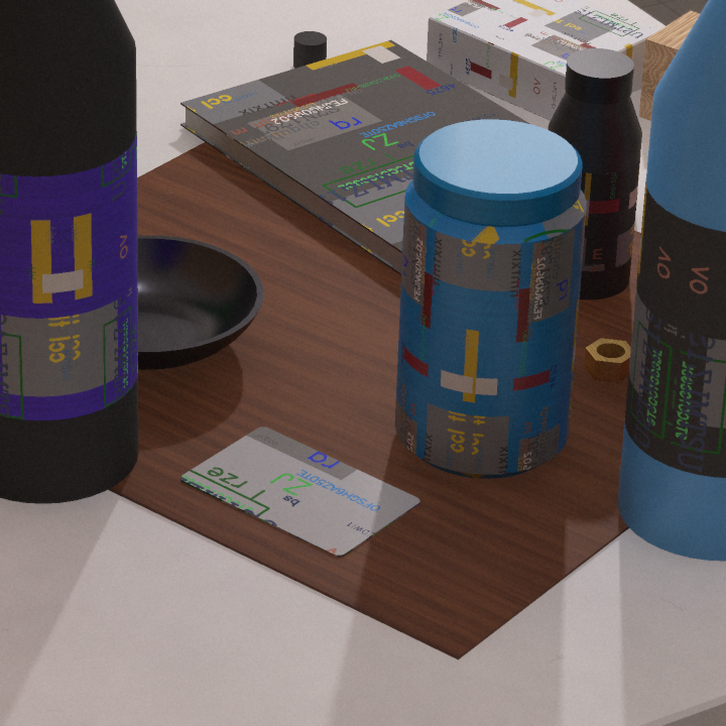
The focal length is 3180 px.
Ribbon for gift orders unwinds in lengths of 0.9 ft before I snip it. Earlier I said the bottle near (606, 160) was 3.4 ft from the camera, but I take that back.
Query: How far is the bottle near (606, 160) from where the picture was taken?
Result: ~4.6 ft.
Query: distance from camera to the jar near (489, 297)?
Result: ~4.2 ft.
